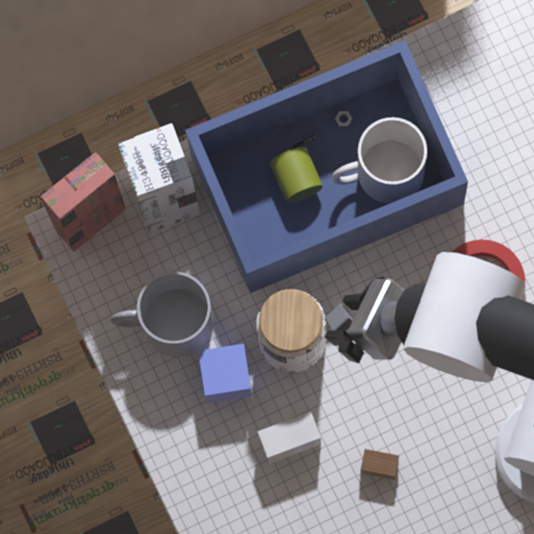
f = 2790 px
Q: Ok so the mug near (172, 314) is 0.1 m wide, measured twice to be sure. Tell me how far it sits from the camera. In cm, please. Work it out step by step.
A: Physical size = 10.0 cm (your figure)
Edges: (141, 293), (210, 335)
Size in pixels = sqrt((210 - 141)^2 + (335 - 293)^2) = 81 px
Distance = focal length * physical size / size in pixels = 2790 * 10.0 / 81 = 344.4 cm
